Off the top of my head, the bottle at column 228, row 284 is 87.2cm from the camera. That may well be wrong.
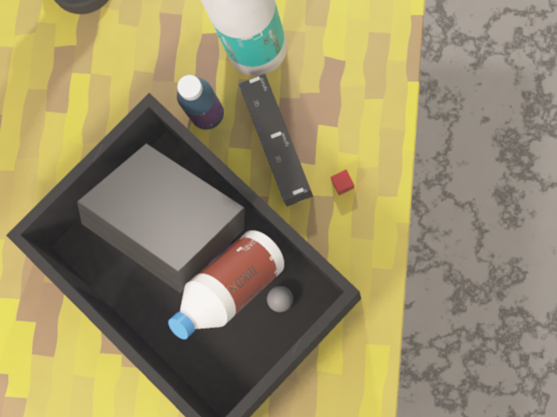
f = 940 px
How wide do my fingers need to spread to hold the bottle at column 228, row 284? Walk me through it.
Depth ≈ 114.9 cm
Endpoints: (205, 267), (242, 307)
Span in pixels = √((242 - 205)² + (307 - 267)²) = 54 px
Real span = depth × span in pixels / focal length = 114.9 × 54 / 940 = 6.6 cm
